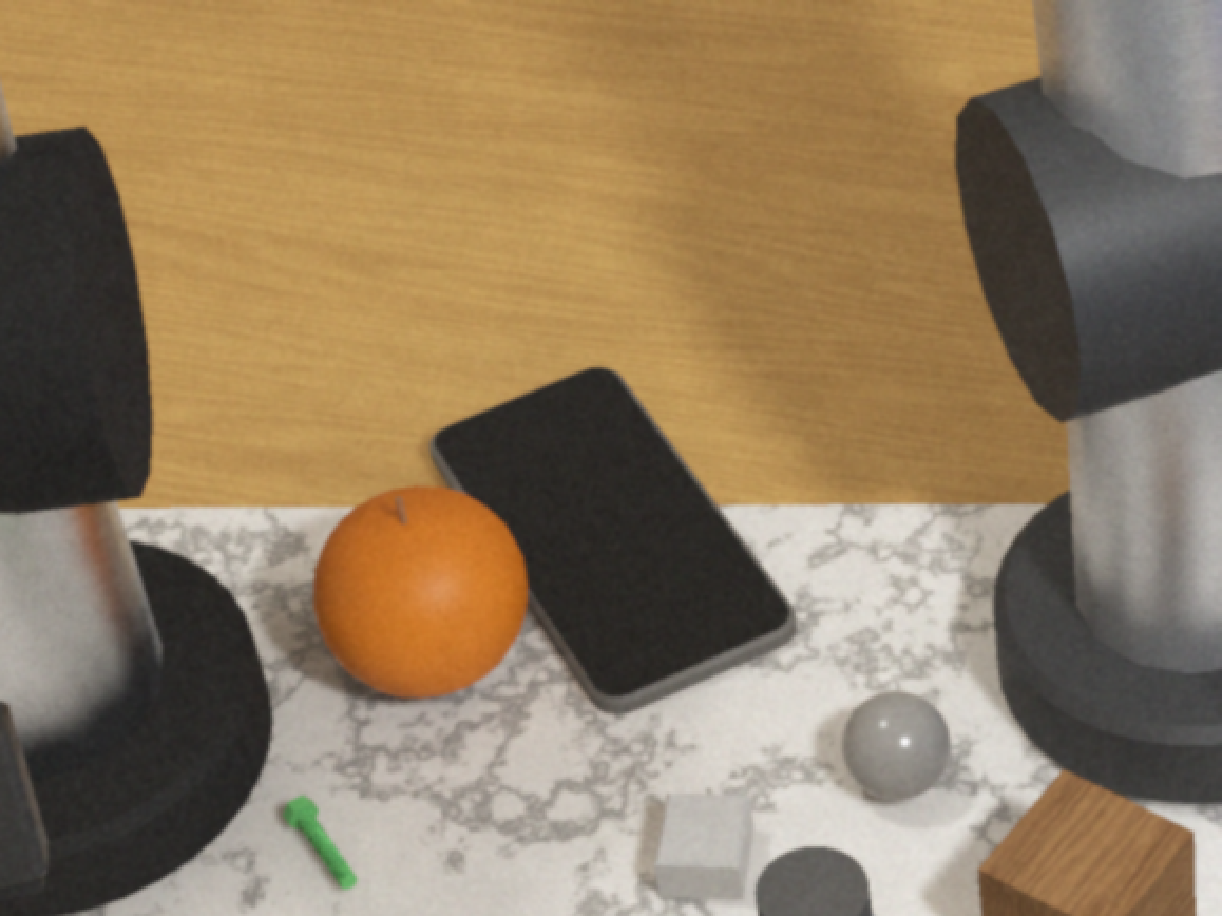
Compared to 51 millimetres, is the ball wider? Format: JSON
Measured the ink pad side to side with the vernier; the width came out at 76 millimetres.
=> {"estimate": false}
